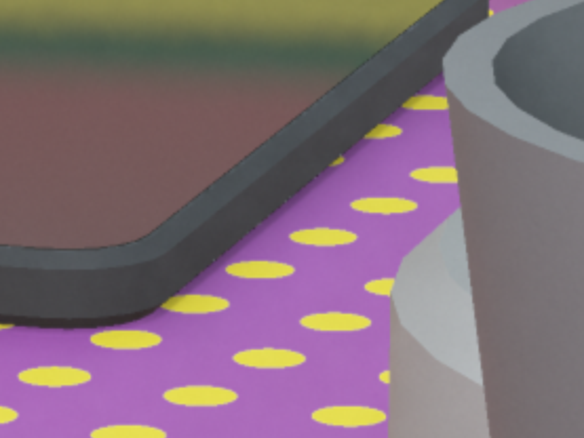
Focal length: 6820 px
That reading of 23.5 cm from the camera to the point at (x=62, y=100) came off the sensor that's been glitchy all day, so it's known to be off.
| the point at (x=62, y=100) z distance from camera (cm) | 74.4 |
